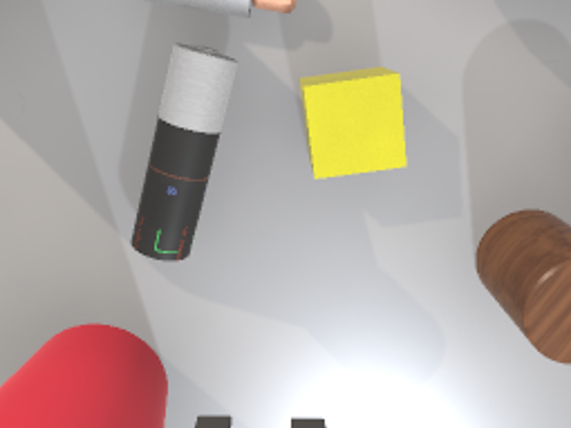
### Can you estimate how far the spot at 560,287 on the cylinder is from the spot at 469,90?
0.072 metres

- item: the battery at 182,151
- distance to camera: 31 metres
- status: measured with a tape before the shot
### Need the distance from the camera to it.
It looks closer to 0.175 metres, so I'd double-check that 31 metres.

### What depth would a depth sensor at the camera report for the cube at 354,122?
0.166 metres

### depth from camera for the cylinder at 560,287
0.168 metres

